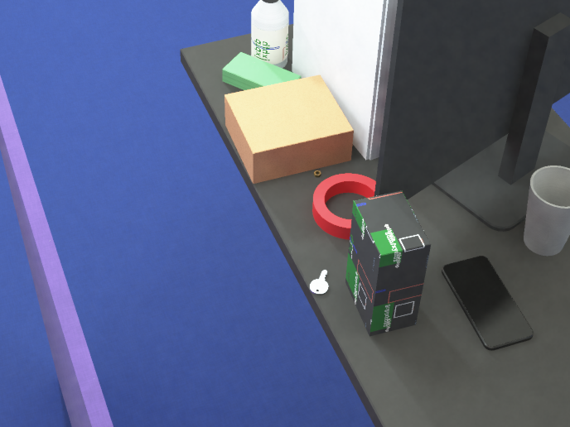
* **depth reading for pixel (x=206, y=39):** 301.5 cm.
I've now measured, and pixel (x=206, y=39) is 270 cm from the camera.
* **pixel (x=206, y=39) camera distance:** 270 cm.
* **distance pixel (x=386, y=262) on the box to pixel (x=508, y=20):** 30.2 cm.
